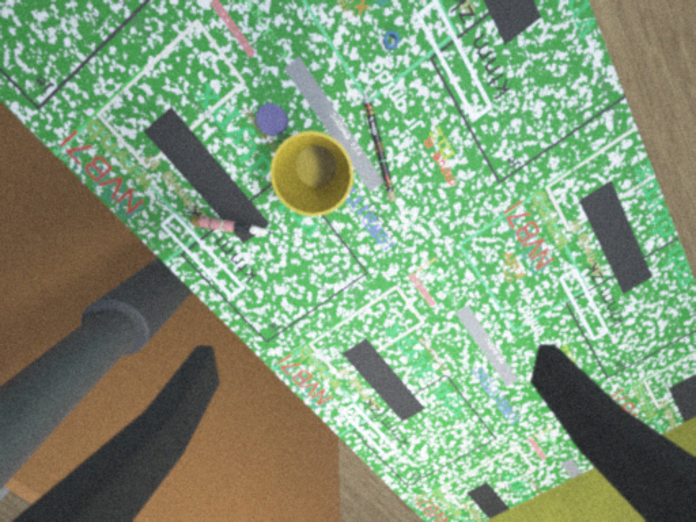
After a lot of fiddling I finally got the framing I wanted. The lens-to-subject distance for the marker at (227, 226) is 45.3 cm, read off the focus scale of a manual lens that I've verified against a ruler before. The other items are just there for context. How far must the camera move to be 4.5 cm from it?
40.8 cm.
